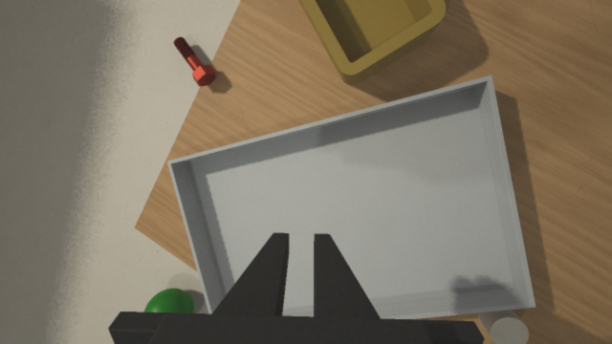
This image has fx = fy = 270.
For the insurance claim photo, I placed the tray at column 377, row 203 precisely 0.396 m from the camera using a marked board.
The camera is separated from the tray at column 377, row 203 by 0.396 m.
